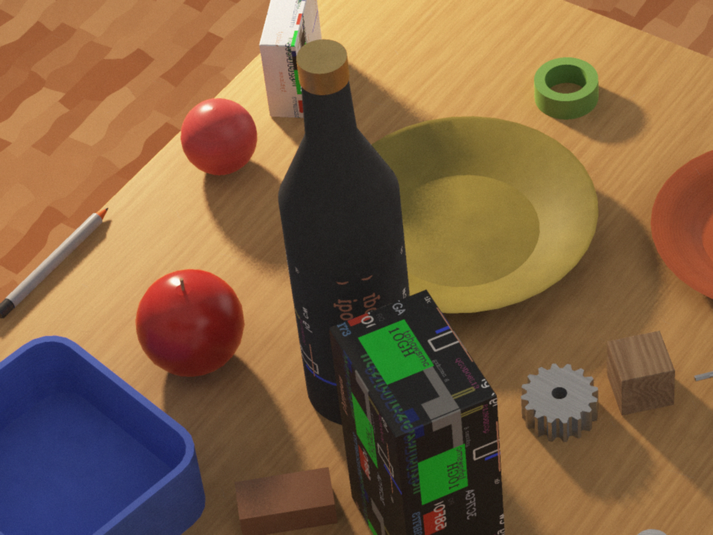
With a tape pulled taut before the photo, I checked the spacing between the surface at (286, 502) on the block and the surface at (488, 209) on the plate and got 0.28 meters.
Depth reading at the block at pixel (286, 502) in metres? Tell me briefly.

The depth is 1.39 meters.

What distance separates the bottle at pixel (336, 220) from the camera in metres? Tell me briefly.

It's 1.31 meters away.

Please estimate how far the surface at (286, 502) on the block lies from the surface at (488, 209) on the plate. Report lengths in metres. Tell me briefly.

No need to estimate: it's 0.28 meters.

